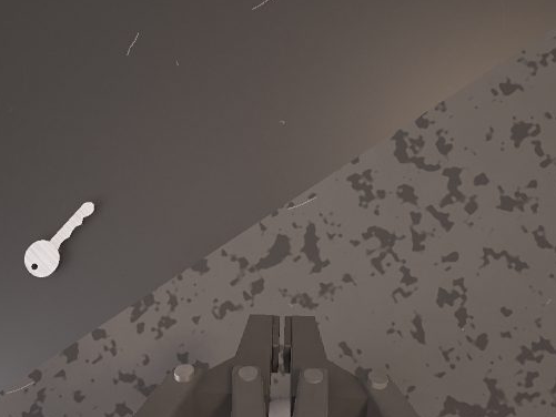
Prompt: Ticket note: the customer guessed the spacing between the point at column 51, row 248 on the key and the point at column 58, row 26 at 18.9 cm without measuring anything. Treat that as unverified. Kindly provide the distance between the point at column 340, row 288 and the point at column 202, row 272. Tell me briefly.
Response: Looks like 7.9 cm.

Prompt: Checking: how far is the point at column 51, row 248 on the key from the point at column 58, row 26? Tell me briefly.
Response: Around 14.1 cm.

